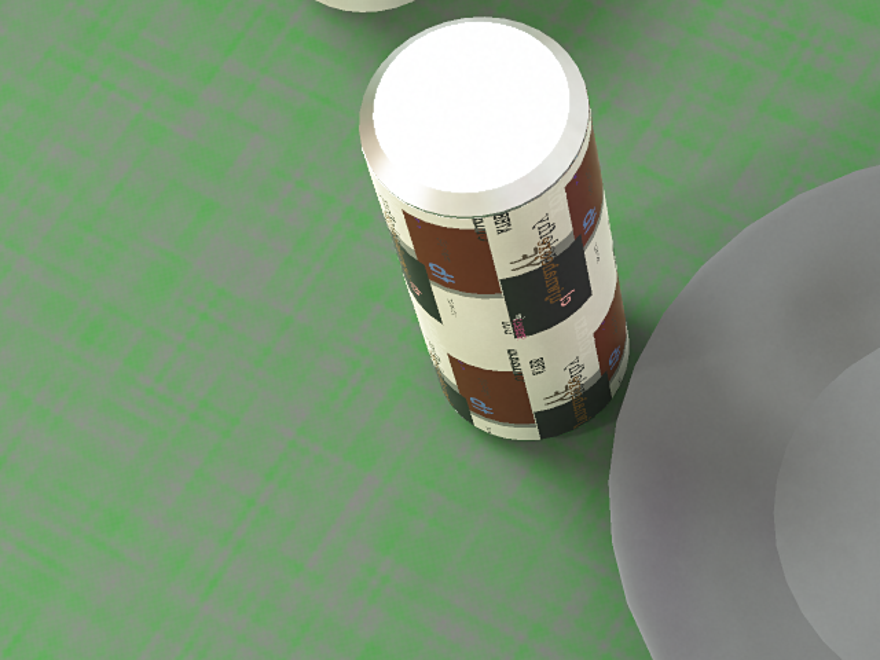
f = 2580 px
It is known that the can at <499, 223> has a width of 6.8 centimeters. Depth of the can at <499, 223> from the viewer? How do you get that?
Physical size = 6.8 cm (from the question)
Opposite edges: (395, 247), (606, 211)
Size in the image = √((606 − 395)² + (247 − 211)²) = 214 px
Depth = focal length × physical size ÷ size in the image = 2580 × 6.8 ÷ 214 = 82.0 cm
